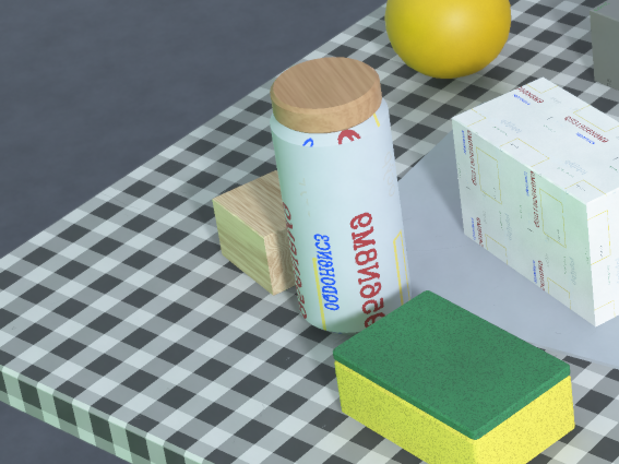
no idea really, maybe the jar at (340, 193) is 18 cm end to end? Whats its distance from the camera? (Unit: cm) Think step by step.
Actual size ≈ 14.9 cm
Edge pixels: (319, 58), (362, 328)
Size in the image = √((362 − 319)² + (328 − 58)²) = 273 px
Focal length ≈ 2200 px
Depth = focal length × actual size / size in the image = 2200 × 14.9 / 273 = 120.1 cm
